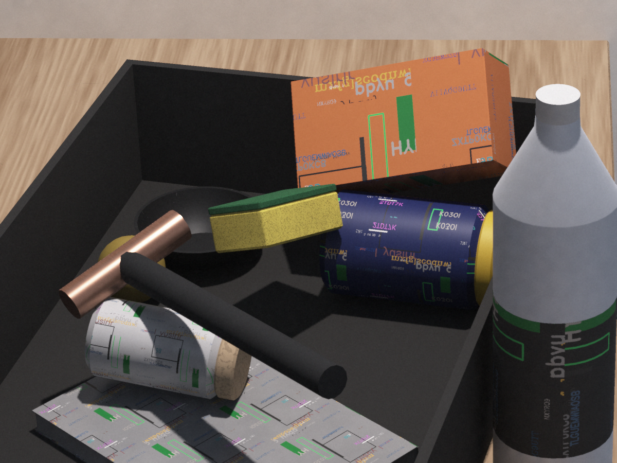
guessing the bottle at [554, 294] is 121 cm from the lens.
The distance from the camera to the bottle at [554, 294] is 168 cm.
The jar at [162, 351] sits 183 cm from the camera.
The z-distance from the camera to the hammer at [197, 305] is 178 cm.
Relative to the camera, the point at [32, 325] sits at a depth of 198 cm.
